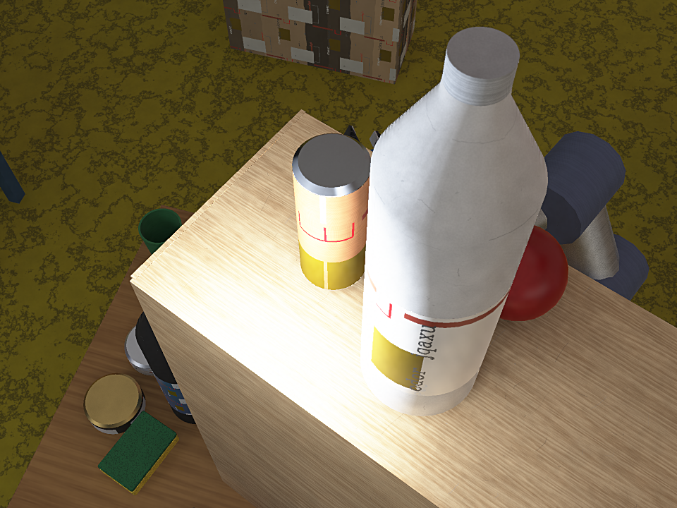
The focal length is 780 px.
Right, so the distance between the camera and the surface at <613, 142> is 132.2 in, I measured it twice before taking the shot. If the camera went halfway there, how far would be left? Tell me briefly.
Going by the figure you gave, it's 66.1 in.

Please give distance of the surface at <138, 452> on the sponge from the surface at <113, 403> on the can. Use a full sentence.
From the surface at <138, 452> on the sponge to the surface at <113, 403> on the can it is 4.2 in.

